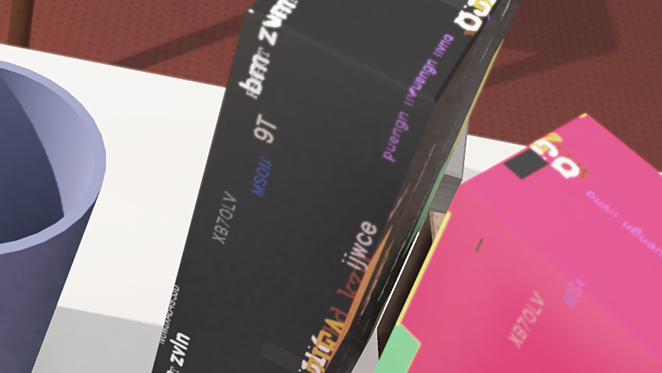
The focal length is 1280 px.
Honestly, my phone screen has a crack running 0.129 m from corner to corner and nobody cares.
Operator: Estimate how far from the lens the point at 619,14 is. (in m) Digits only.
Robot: 2.286
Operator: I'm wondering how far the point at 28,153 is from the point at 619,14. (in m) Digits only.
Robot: 2.044
